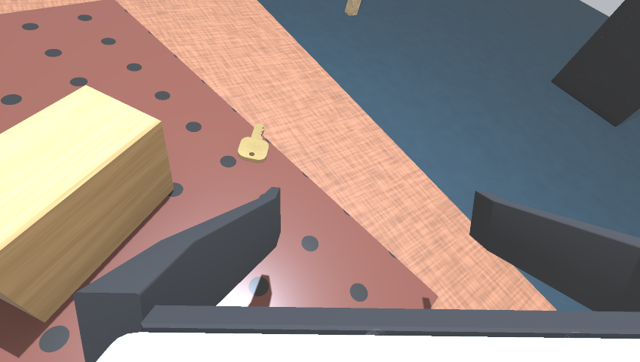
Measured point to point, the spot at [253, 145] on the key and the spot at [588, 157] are 182 centimetres apart.
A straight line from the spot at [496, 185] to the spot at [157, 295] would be 137.1 centimetres long.
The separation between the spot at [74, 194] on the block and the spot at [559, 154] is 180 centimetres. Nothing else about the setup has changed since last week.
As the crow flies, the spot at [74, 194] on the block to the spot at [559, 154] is 180 centimetres.
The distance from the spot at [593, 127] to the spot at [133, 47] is 216.3 centimetres.
